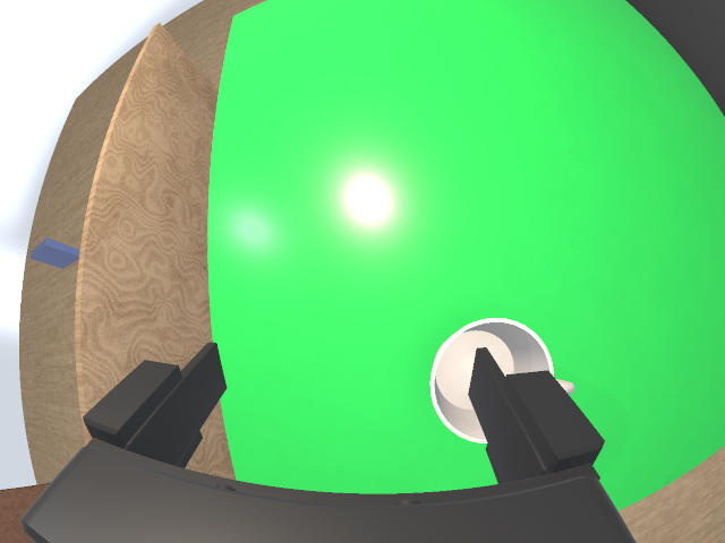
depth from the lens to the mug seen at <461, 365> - 30.2 centimeters
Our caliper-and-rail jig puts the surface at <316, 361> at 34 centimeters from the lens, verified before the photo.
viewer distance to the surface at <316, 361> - 34 centimeters
